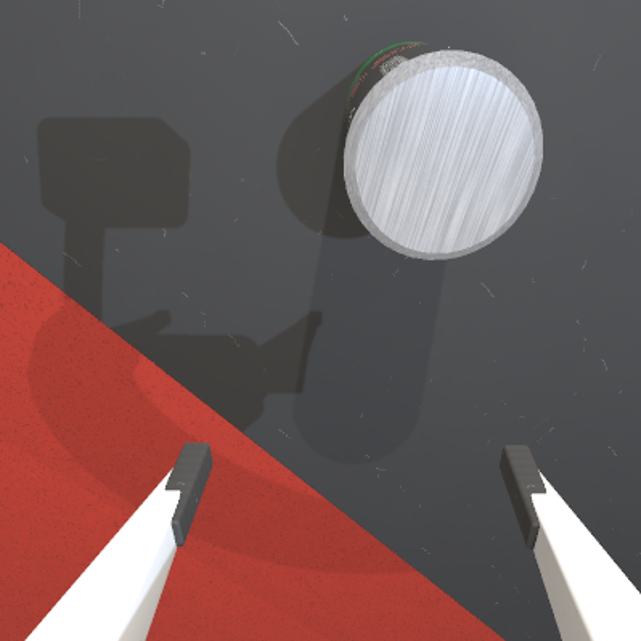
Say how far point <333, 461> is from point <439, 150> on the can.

approx. 11 in

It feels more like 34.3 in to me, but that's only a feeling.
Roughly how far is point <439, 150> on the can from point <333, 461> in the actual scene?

approx. 11 in

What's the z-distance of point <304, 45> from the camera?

approx. 10.6 in

